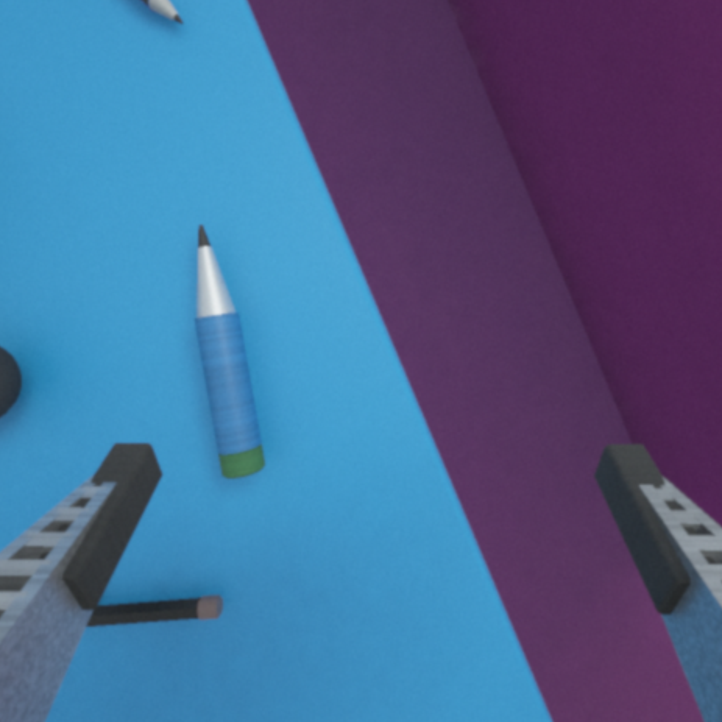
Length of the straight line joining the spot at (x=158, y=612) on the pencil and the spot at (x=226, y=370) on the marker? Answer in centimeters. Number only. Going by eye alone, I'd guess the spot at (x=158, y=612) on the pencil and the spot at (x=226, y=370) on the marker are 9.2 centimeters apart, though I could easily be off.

11.5

